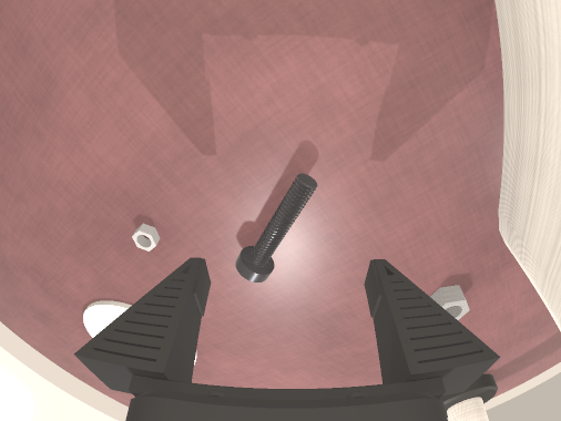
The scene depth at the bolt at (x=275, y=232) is 14.1 centimetres.
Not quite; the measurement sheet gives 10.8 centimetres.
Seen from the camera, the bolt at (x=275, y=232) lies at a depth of 10.8 centimetres.
